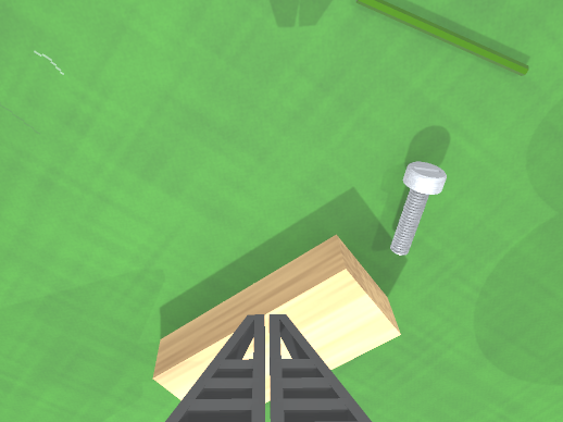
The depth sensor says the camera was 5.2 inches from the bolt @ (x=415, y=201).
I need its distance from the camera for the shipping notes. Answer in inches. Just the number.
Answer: 5.2
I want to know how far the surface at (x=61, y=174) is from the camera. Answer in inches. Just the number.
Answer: 5.1
